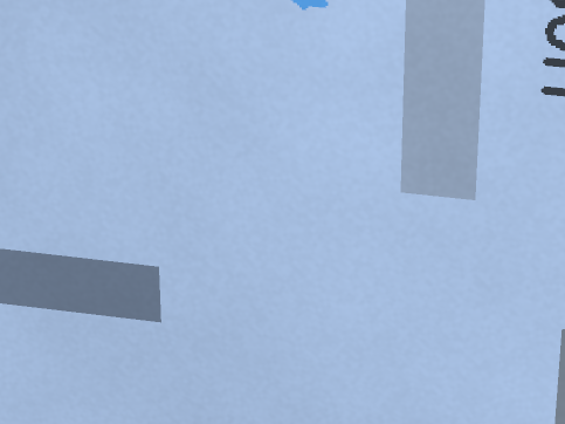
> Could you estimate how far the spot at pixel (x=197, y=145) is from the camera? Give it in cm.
22 centimeters.
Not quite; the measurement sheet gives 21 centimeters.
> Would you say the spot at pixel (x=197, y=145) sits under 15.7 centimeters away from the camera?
No.
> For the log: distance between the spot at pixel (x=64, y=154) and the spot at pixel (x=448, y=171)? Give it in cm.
4 centimeters.
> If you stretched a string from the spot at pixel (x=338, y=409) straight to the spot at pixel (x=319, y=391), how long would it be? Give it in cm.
0.3 centimeters.
